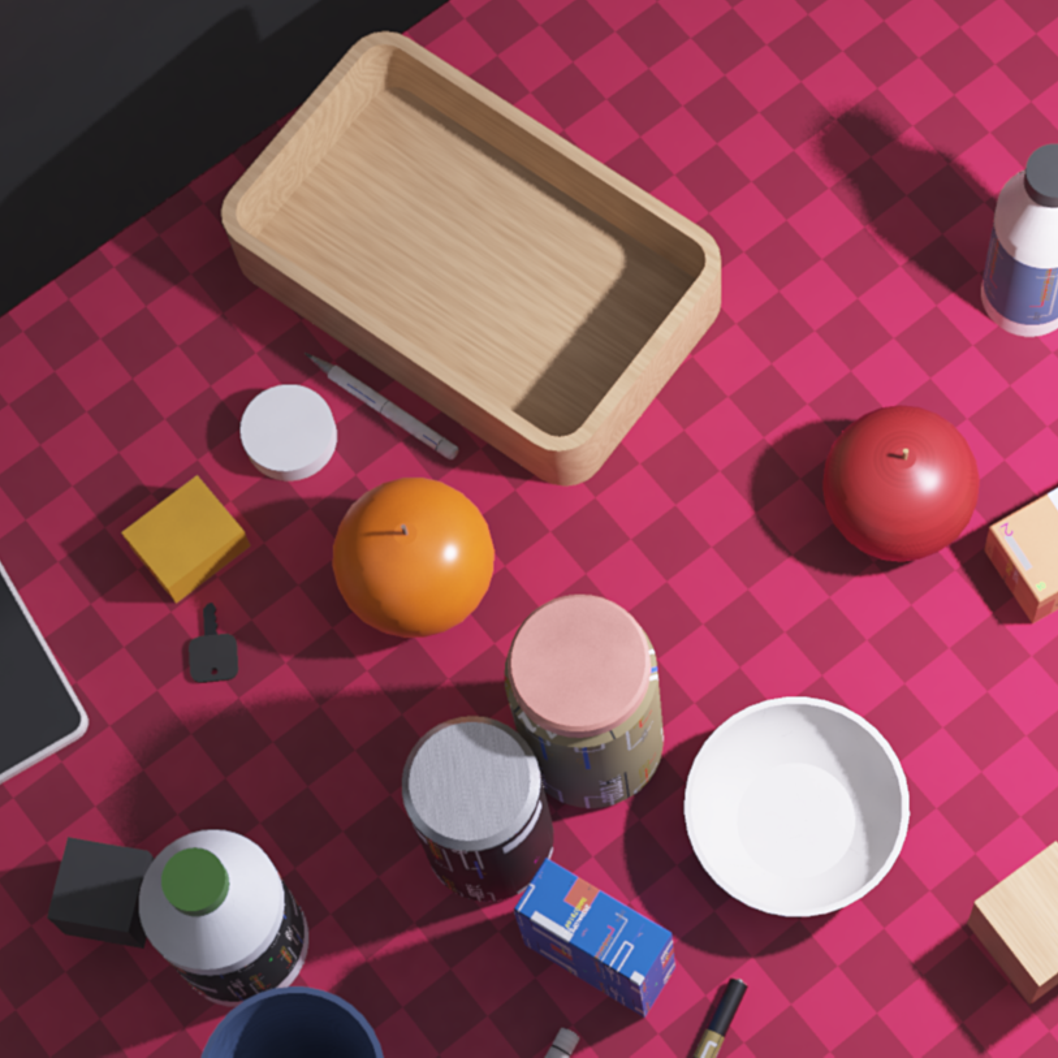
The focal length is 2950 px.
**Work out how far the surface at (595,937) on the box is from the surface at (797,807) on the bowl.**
0.5 feet

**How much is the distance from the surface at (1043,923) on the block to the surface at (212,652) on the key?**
1.5 feet

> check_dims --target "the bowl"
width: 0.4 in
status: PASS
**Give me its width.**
I think there's been a mix-up: it looks like 0.4 feet, not 0.4 in.

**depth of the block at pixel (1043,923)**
4.8 feet

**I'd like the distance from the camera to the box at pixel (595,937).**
4.6 feet

